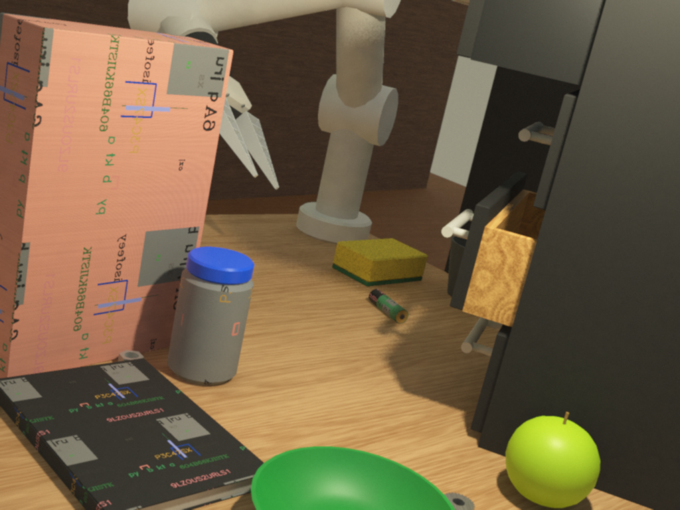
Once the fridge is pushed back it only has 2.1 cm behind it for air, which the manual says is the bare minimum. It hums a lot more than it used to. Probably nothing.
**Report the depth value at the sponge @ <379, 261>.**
113.5 cm, roughly.

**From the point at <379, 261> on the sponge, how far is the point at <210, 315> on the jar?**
Estimated: 42 cm.

